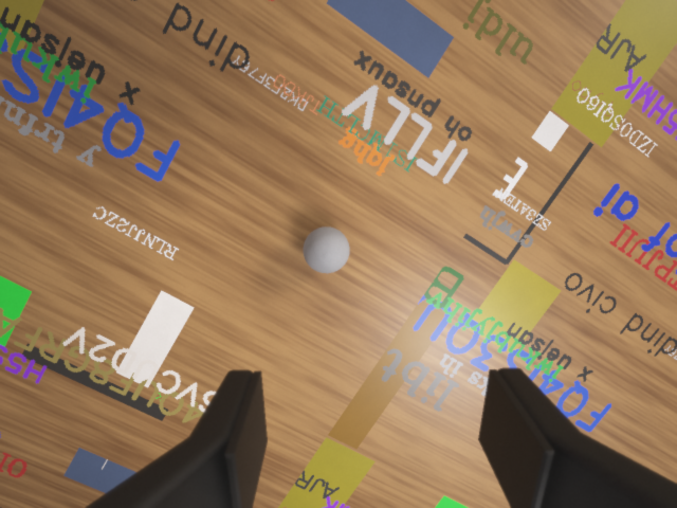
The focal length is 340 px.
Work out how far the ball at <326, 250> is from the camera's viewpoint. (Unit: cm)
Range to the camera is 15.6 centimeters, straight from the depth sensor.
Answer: 15.6 centimeters.
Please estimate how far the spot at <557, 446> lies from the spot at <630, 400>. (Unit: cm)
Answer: I get 21.4 centimeters.
